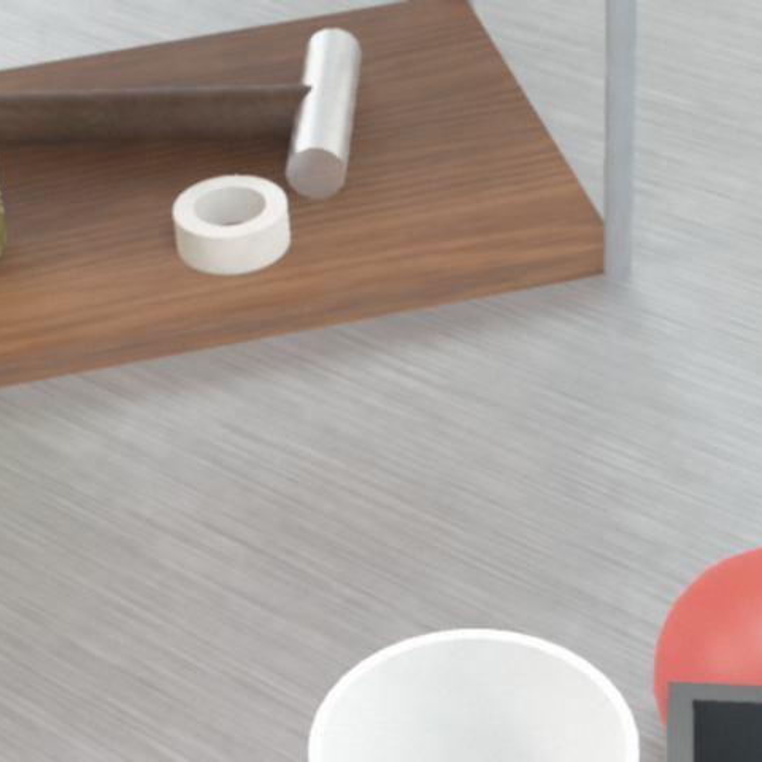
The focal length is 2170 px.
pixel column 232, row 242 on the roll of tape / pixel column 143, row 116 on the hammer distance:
4.6 in
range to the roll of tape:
36.5 in
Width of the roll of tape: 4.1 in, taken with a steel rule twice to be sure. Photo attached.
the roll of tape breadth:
4.1 in
